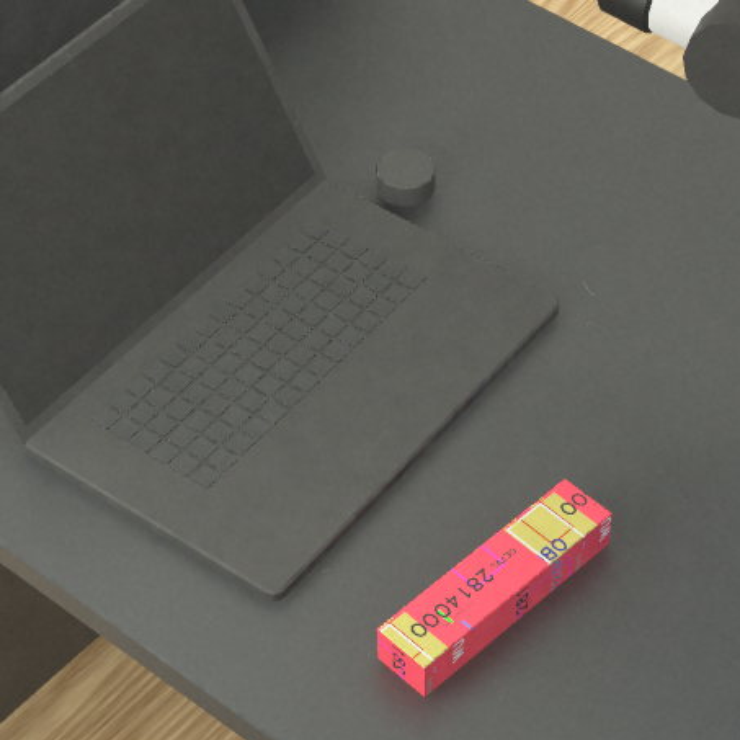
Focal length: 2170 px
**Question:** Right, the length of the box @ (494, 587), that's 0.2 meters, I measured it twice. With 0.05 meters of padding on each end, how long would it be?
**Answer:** It works out to 0.3 meters.

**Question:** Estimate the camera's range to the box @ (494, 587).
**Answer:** That's 1.57 meters.

